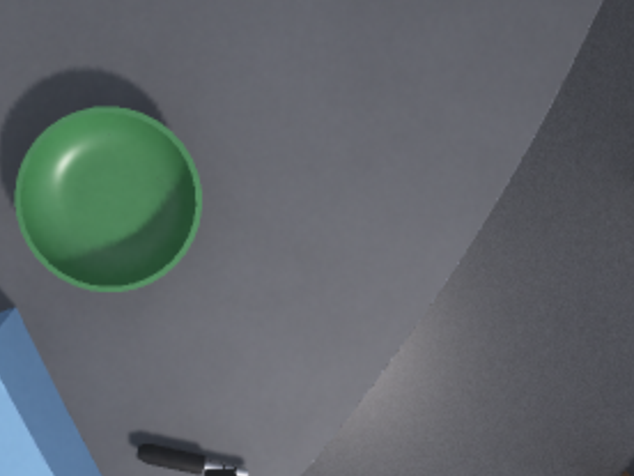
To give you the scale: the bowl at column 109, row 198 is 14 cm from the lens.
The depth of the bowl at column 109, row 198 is 14 cm.
